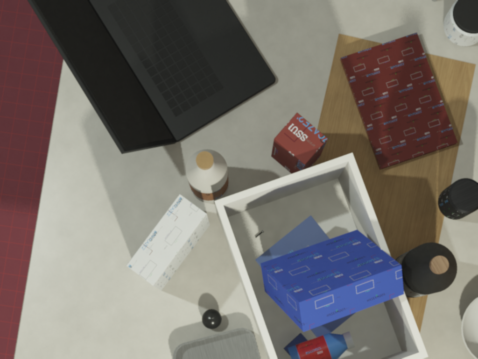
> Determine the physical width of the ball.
Approx. 0.04 m
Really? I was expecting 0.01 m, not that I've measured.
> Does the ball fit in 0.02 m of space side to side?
No
